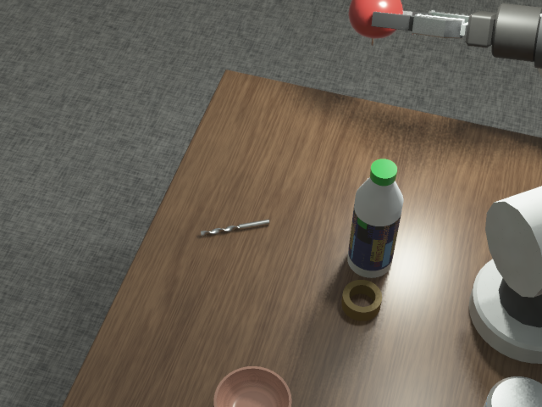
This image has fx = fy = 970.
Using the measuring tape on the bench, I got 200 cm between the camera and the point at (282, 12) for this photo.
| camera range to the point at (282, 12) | 200 cm |
